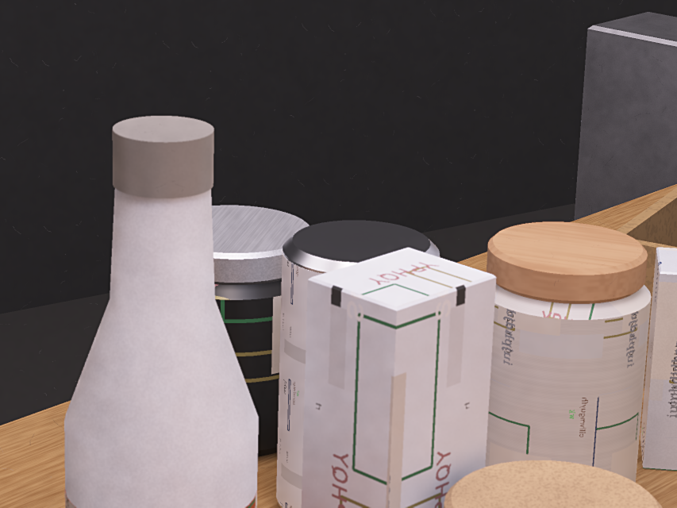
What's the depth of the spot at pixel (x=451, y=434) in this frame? about 64.6 cm
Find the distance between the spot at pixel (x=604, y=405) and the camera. about 84.9 cm
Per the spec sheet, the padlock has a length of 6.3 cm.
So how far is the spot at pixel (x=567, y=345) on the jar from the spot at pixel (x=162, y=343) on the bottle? about 26.3 cm
